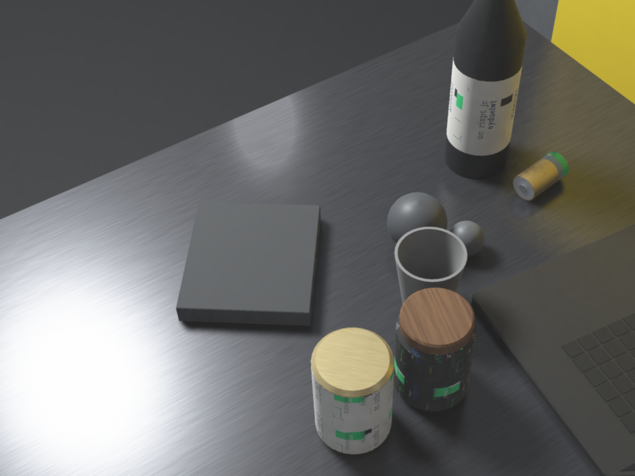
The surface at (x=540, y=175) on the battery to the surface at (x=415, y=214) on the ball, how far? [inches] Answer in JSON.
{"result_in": 7}
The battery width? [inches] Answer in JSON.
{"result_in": 1.3}
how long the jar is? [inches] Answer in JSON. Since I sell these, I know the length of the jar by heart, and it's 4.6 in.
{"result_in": 4.6}
